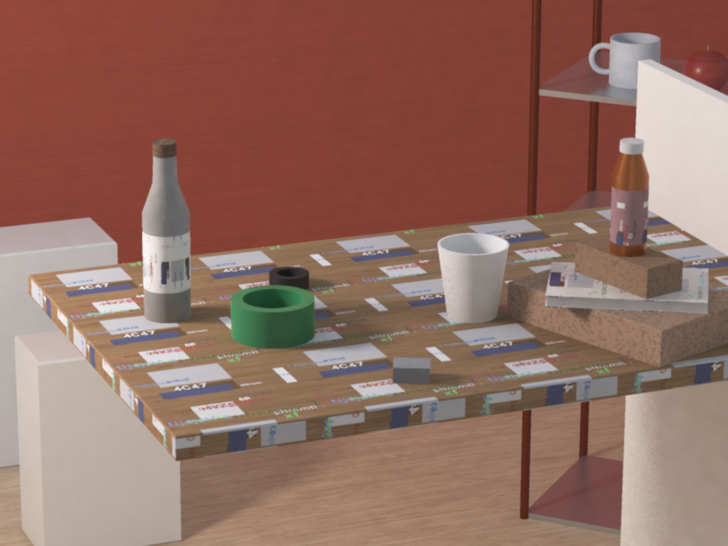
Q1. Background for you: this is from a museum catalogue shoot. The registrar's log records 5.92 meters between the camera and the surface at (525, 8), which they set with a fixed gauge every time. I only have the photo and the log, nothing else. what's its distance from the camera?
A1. 5.92 meters

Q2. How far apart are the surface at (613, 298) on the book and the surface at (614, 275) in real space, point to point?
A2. 0.05 meters

